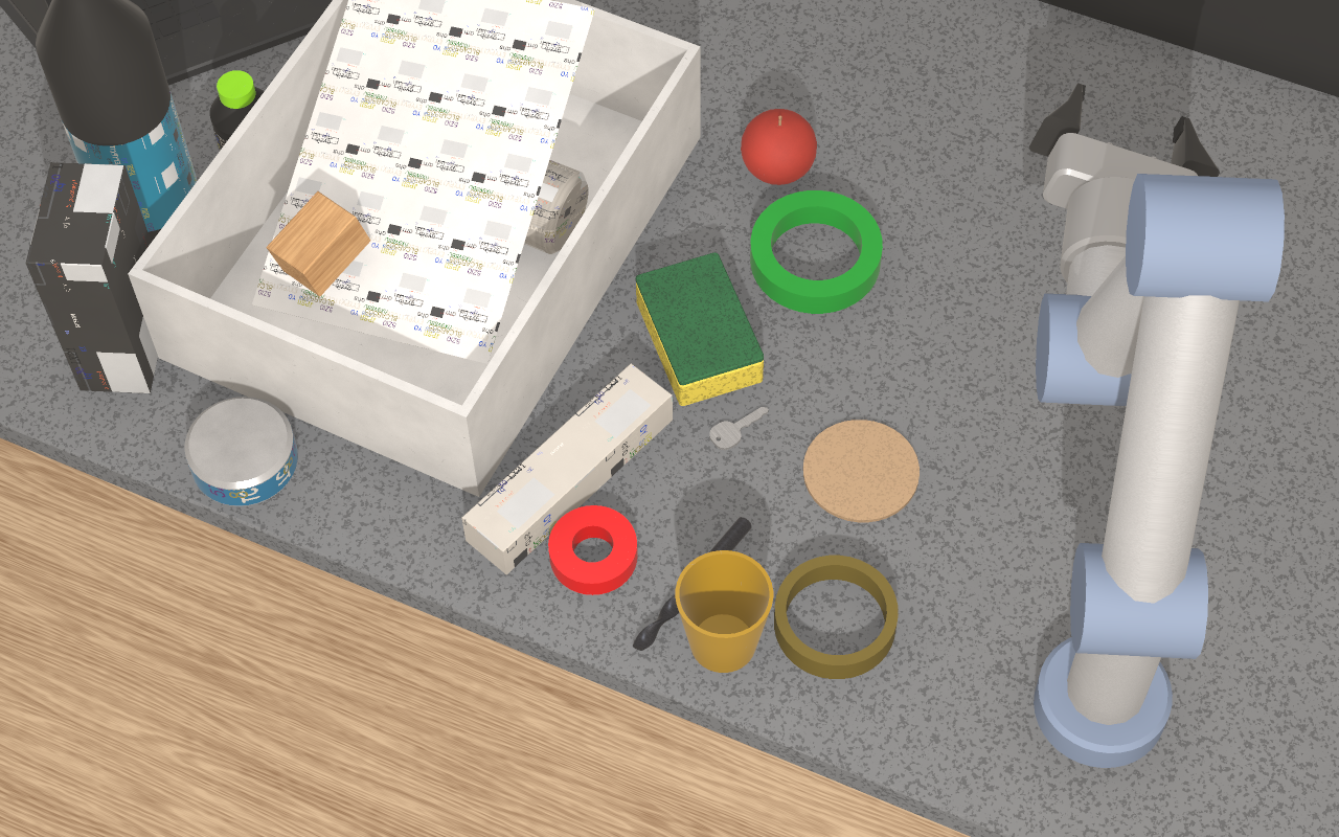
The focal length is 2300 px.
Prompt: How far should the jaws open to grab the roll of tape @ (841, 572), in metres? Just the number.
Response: 0.09

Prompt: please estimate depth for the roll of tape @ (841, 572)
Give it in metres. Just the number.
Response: 1.76

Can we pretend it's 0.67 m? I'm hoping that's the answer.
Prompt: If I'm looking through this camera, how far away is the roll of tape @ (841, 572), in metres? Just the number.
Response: 1.76

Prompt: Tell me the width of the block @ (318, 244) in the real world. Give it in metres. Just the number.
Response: 0.07

